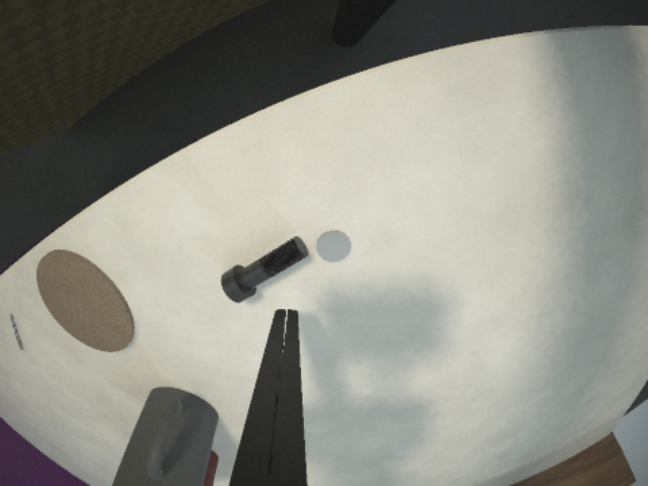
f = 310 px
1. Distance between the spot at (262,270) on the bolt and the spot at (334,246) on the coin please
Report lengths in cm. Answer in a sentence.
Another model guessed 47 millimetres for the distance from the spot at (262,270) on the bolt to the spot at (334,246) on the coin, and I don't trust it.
I get 3.8 centimeters.
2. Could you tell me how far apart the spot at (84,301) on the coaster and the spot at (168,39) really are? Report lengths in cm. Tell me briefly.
roughly 86 centimeters
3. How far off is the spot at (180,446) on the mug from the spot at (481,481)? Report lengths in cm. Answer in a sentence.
It comes to 50 centimeters.
